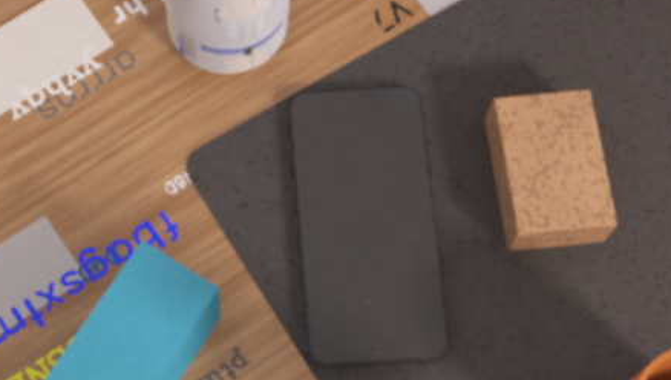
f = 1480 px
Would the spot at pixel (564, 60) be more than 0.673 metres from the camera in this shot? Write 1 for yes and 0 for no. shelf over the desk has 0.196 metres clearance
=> 1
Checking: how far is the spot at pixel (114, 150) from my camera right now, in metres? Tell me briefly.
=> Somewhere near 0.828 metres.
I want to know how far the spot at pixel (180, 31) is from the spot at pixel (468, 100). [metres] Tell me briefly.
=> My estimate is 0.169 metres.
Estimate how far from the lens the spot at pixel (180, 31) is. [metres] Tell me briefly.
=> It's 0.814 metres away.
